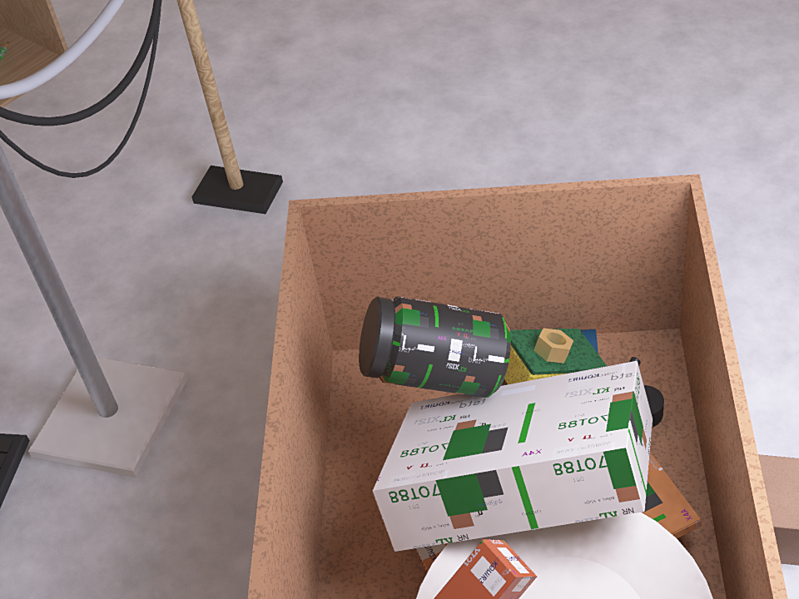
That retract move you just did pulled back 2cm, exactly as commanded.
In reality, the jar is 8cm wide.
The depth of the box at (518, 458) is 107cm.
